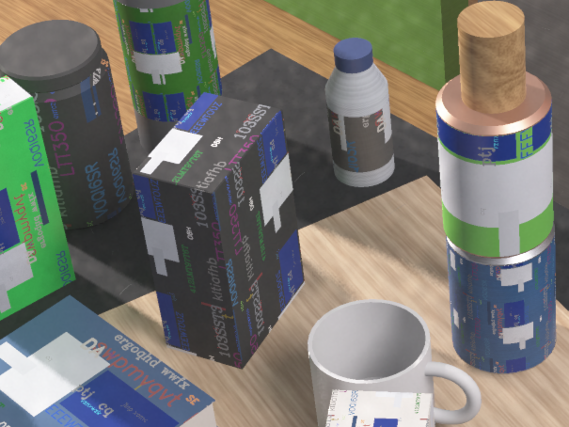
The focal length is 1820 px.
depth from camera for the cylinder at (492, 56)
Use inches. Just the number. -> 44.6
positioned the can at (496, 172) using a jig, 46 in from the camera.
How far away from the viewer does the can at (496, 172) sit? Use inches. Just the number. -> 46
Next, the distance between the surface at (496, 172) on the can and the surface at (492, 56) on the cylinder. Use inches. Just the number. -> 3.1
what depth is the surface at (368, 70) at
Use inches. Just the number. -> 55.9
